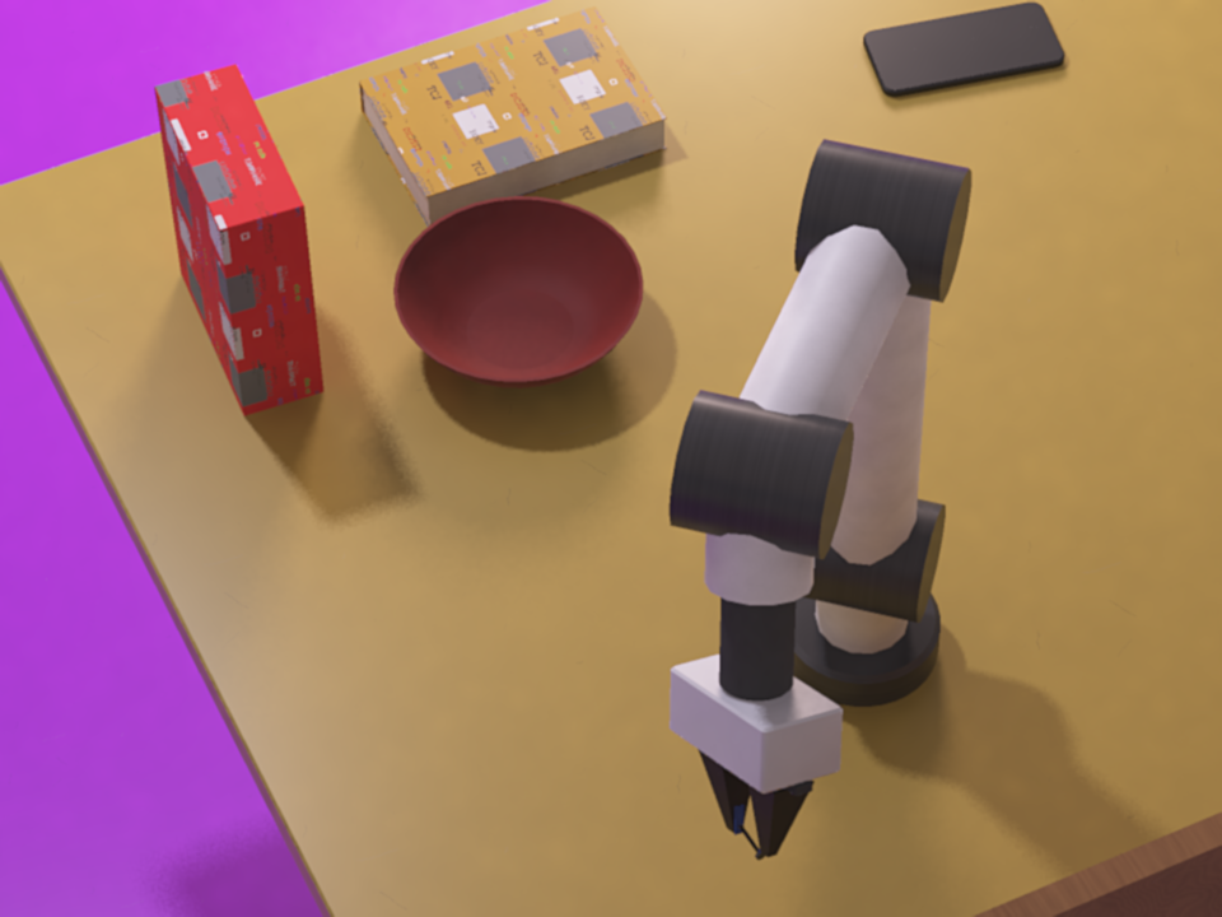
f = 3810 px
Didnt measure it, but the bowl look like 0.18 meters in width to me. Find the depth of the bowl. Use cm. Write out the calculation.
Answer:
Actual span: about 18.5 cm
Edge pixels: (393, 292), (642, 292)
Apparent span = 642 - 393 = 249 px
Distance from the camera = focal length * actual span / apparent span = 3810 * 18.5 / 249 = 283.1 cm
